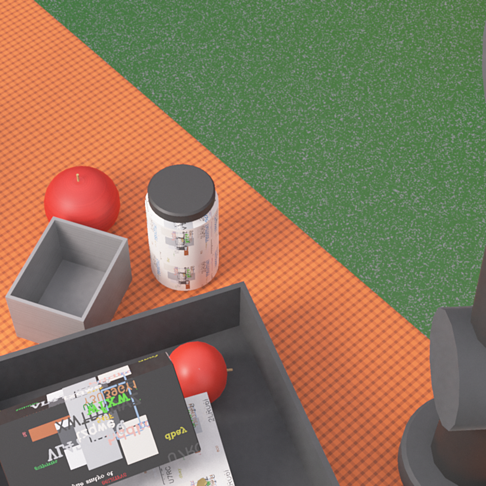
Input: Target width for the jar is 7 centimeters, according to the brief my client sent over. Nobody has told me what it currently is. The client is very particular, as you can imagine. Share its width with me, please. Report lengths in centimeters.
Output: About 7.3 cm
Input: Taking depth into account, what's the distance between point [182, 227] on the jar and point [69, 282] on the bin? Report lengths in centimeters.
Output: About 17 cm
